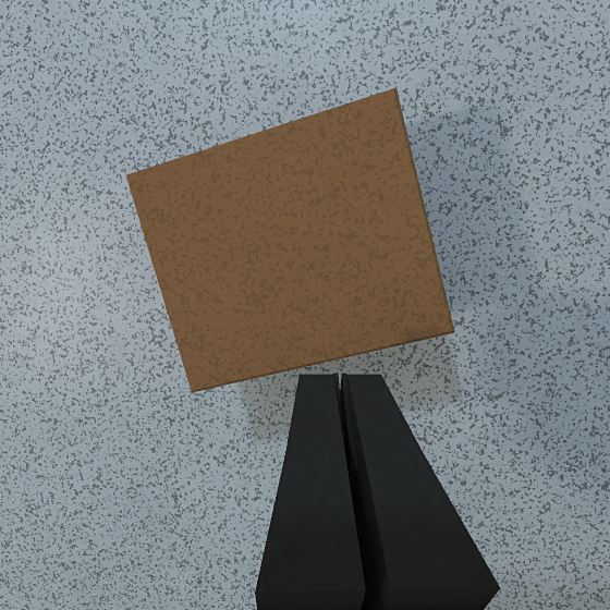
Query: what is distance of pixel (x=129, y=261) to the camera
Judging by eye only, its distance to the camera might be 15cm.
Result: About 17.9cm.
